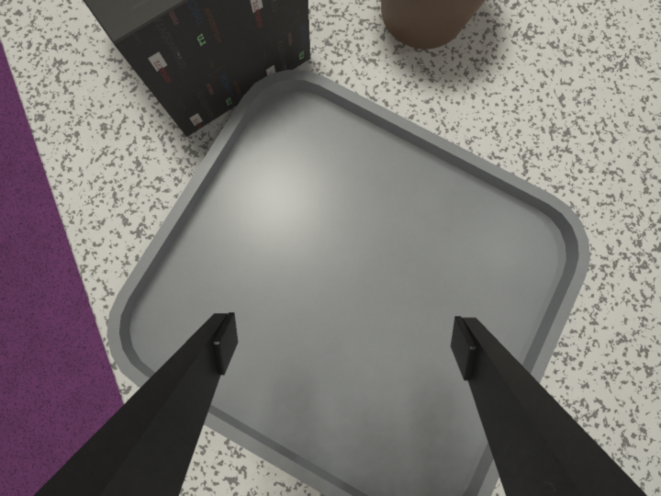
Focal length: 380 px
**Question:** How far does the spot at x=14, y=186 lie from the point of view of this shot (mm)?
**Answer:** Around 951 mm.

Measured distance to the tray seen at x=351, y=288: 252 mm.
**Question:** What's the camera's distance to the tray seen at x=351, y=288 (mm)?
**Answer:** 252 mm.

